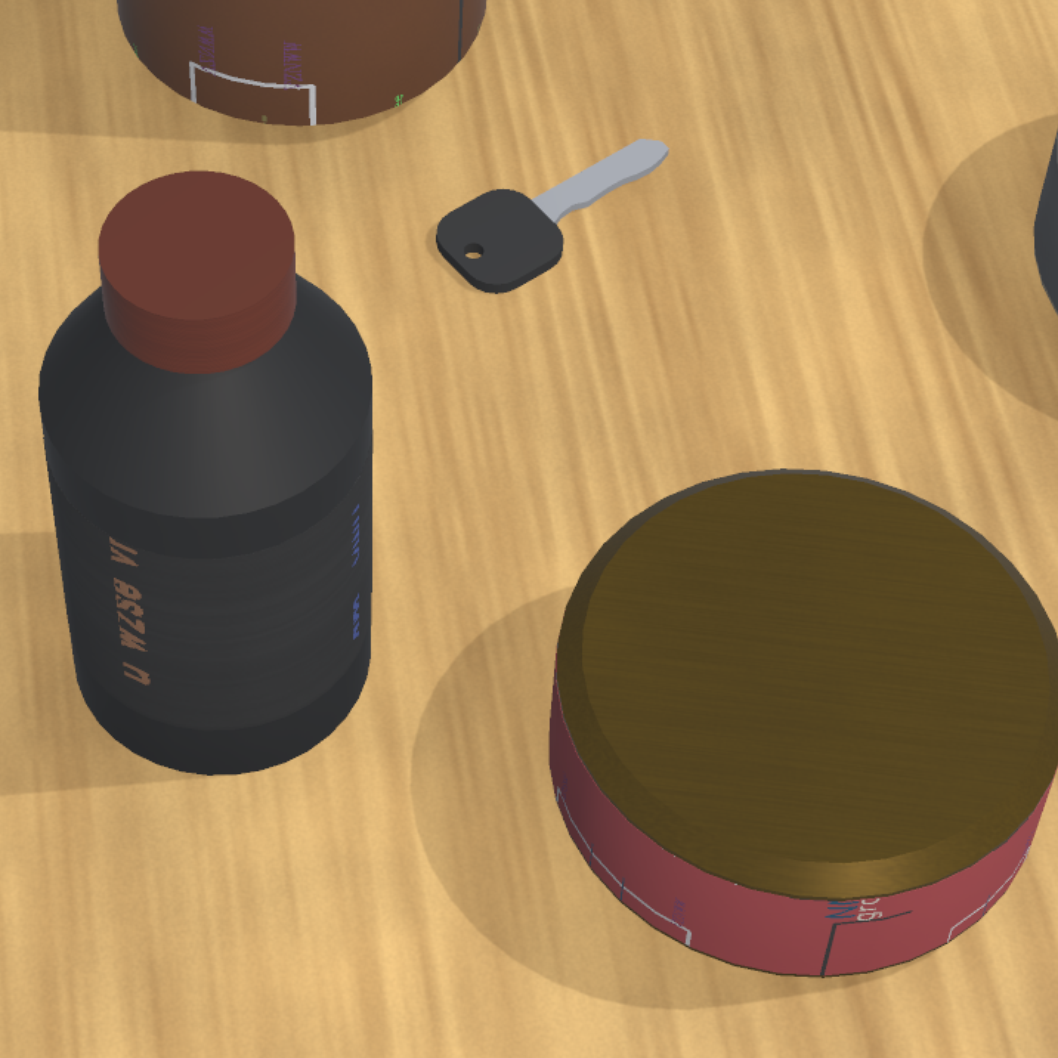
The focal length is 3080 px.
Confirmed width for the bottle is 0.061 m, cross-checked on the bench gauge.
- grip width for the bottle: 0.061 m
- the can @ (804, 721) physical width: 0.098 m
